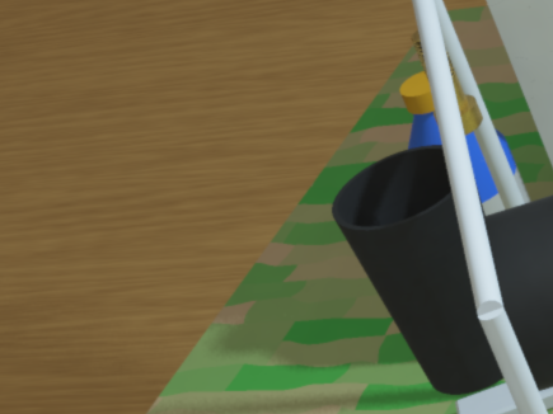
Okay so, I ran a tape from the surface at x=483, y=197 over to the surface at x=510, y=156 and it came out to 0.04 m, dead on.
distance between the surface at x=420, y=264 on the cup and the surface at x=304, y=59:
2.71 m
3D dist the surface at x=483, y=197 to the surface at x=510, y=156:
0.04 m
